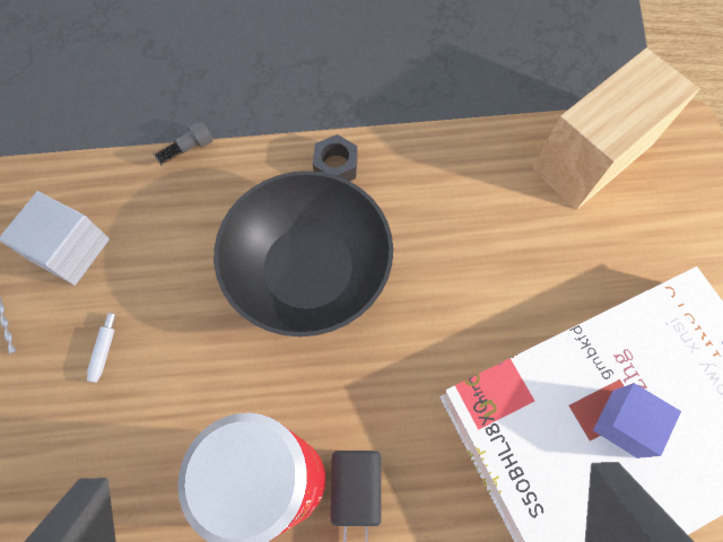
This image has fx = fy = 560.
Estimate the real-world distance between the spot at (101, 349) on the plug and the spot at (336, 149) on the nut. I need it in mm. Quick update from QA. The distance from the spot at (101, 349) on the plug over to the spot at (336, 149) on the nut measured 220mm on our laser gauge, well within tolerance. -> 220mm
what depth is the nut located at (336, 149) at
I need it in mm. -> Depth: 433mm.
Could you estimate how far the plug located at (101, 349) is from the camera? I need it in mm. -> The depth is 377mm.
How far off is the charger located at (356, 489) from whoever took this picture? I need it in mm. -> Depth: 333mm.
